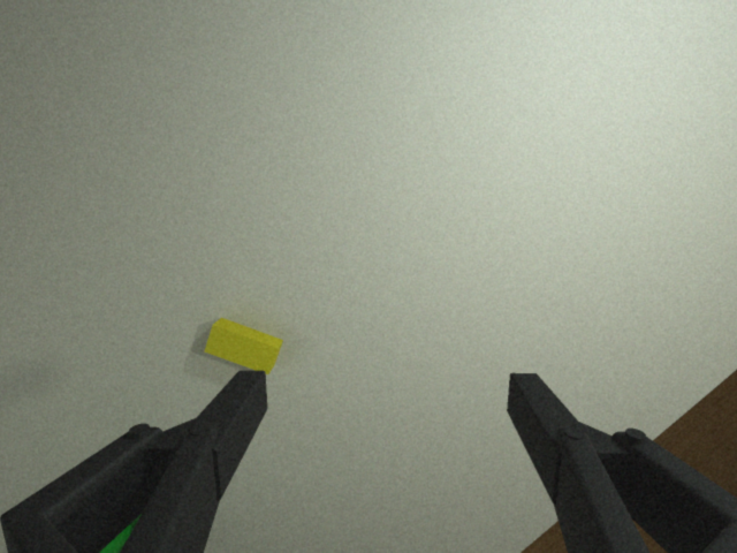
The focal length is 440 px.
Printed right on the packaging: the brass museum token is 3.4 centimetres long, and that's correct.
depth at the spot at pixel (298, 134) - 43.6 centimetres.
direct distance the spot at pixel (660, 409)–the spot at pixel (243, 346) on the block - 46.6 centimetres.
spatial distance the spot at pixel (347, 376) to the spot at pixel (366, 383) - 2.3 centimetres.
